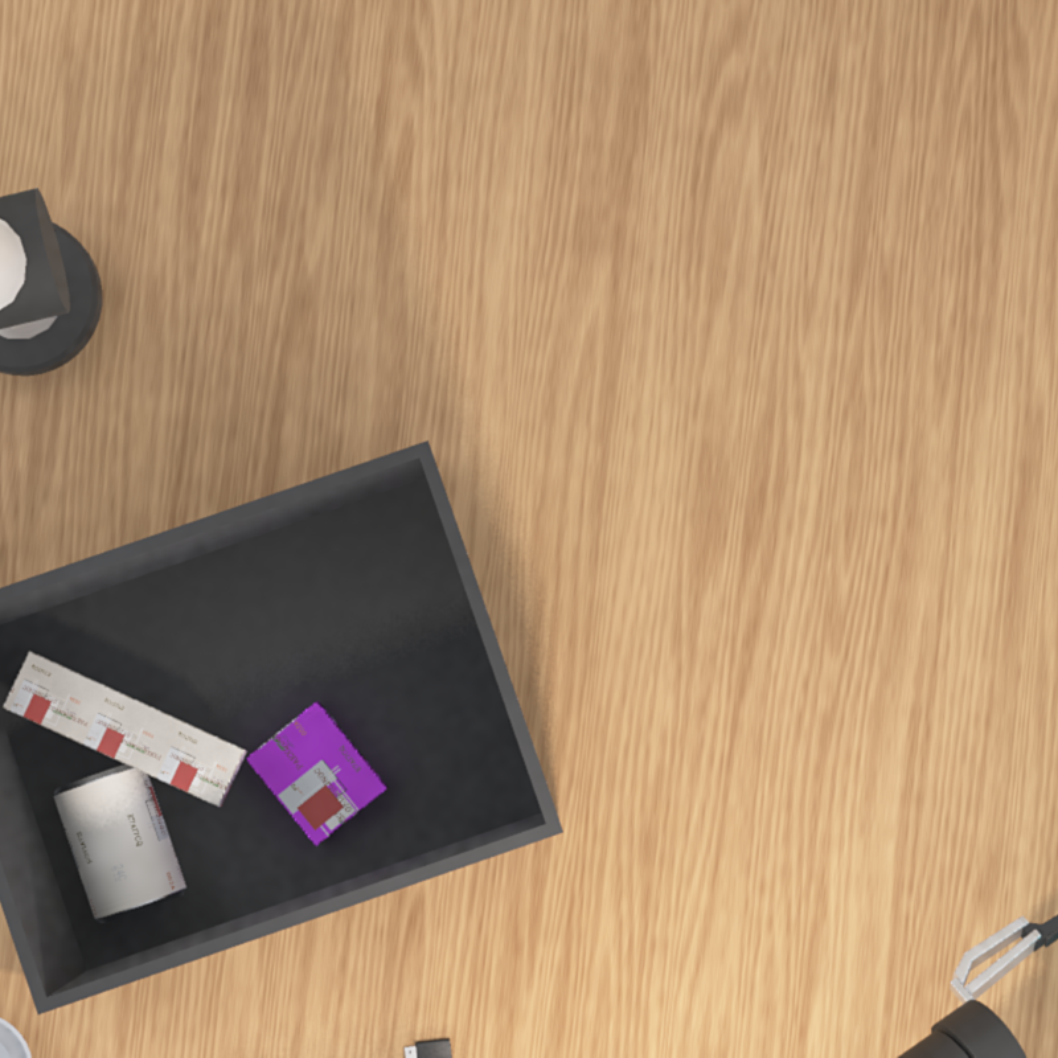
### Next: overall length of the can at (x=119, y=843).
0.11 metres

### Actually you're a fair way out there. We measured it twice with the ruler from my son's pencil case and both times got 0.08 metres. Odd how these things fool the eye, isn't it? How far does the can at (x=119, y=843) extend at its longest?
0.08 metres

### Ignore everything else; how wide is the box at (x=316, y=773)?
0.05 metres

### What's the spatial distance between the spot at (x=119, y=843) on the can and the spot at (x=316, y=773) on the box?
0.12 metres

